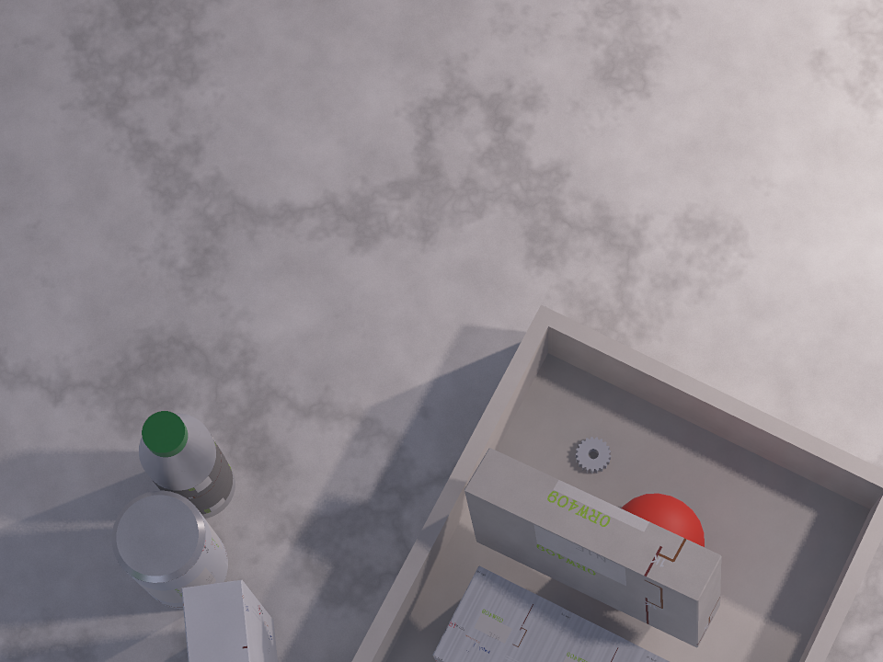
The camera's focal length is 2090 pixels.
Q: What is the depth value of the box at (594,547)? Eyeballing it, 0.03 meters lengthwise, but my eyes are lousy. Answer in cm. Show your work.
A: True size ≈ 19.4 cm
Endpoints: (467, 485), (718, 606)
Size in the image = sqrt((718 - 467)^2 + (606 - 485)^2) = 279 px
Distance from the camera = focal length * true size / size in the image = 2090 * 19.4 / 279 = 145.3 cm
